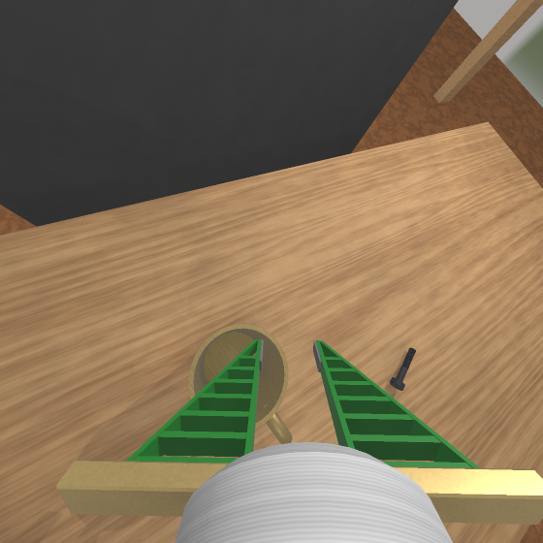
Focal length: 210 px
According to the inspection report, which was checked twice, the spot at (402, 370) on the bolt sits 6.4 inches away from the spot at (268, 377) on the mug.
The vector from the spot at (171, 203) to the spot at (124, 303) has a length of 4.7 inches.
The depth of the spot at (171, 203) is 9.5 inches.
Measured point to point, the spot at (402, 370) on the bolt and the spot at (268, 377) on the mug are 6.4 inches apart.
